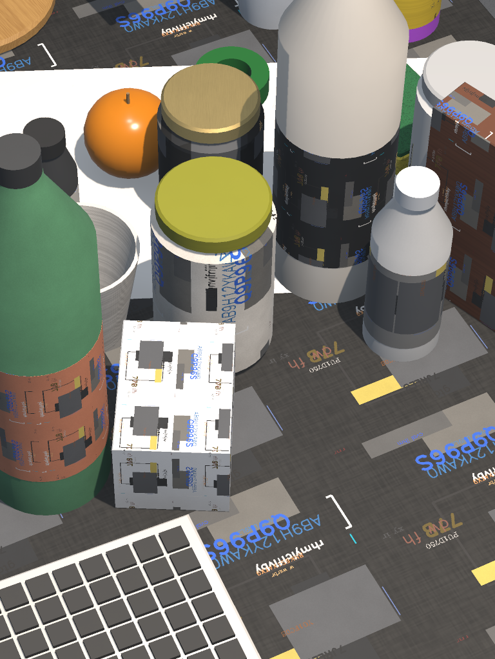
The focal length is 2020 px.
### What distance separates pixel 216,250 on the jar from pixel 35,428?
About 0.6 feet

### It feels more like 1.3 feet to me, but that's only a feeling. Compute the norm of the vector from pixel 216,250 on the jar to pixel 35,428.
About 0.6 feet

